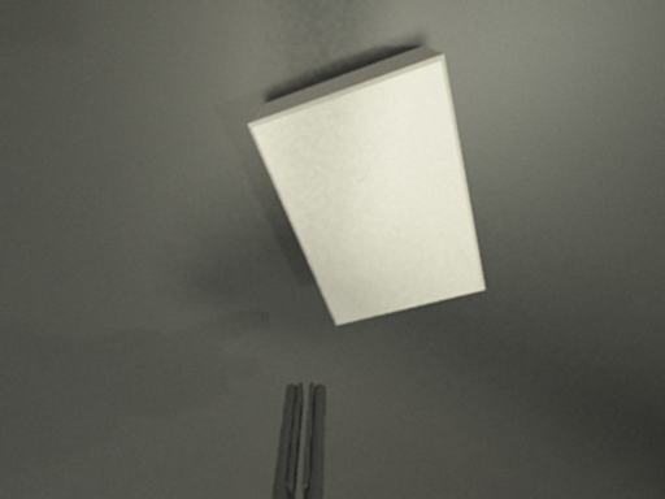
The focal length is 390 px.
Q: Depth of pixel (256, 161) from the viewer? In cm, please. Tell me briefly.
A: 14.7 cm or so.
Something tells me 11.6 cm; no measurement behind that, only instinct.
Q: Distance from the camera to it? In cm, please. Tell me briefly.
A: About 14.7 cm from the camera.
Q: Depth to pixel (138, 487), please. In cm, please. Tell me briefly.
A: It's about 26.8 cm away.
